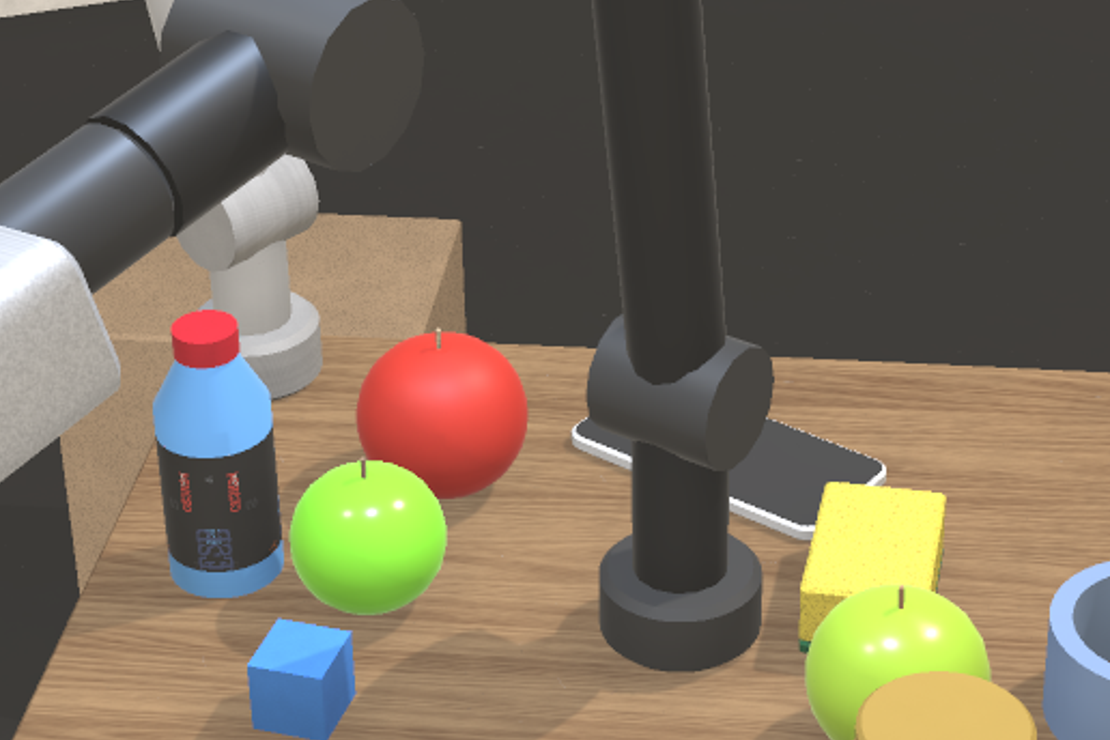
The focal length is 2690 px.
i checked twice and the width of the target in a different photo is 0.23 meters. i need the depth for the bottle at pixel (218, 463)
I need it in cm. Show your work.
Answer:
Real span ≈ 5.2 cm
Endpoints: (157, 459), (273, 448)
Span in the image = √((273 - 157)² + (459 - 448)²) = 117 px
Depth = focal length · real span / span in the image = 2690 · 5.2 / 117 = 119.6 cm
